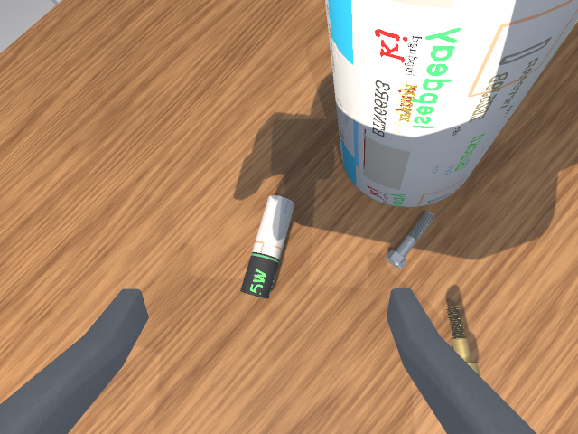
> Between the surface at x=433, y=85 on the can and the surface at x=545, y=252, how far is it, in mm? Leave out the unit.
110
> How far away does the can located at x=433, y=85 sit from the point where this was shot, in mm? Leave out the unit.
81
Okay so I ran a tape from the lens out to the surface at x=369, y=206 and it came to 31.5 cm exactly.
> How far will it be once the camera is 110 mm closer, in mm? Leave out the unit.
205
